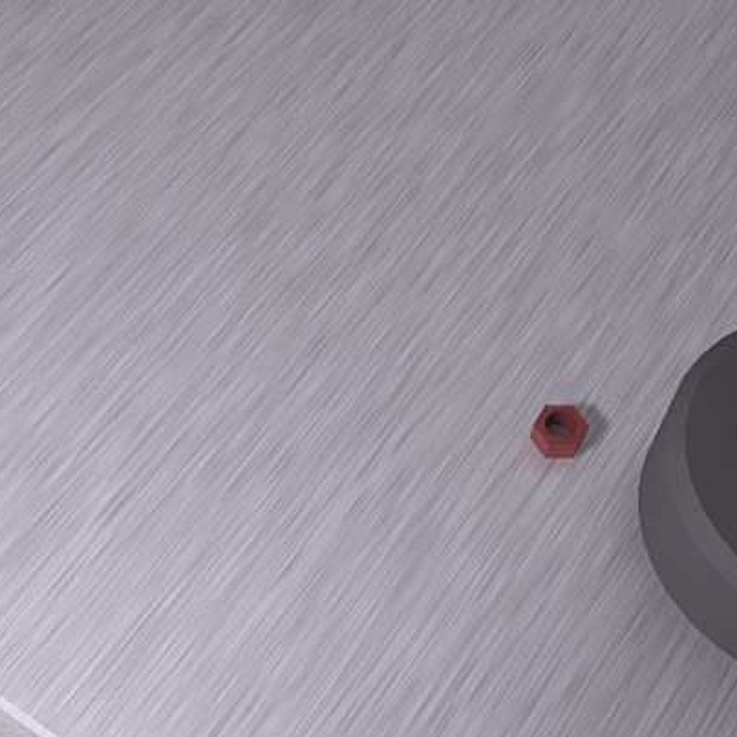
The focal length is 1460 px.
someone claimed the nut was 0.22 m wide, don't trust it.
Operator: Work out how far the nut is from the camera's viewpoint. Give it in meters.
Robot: 0.393 m
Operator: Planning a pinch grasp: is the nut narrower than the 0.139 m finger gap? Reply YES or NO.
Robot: YES
